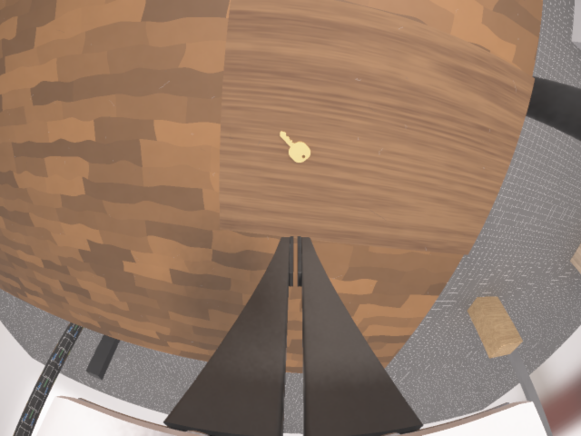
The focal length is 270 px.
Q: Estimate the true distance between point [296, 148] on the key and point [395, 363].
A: 91.8 in
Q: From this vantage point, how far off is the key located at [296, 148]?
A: 11.7 in
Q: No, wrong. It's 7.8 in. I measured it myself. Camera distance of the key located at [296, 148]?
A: 7.8 in
